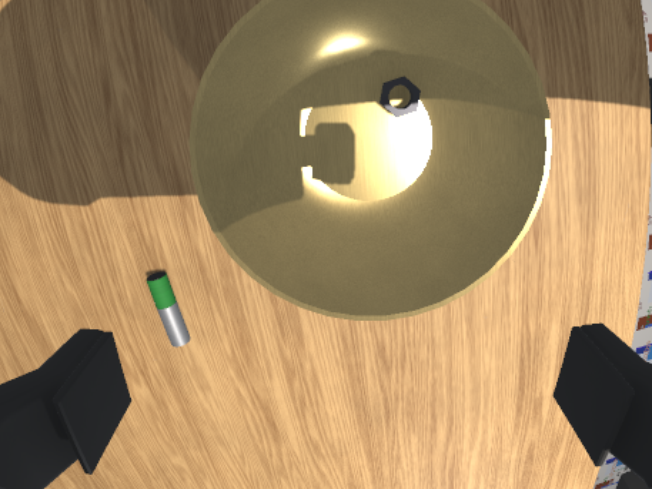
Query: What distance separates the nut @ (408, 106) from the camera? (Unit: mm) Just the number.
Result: 225
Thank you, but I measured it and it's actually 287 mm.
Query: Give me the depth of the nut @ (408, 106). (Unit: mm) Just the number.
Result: 287
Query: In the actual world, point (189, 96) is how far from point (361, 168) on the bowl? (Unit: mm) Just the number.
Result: 137
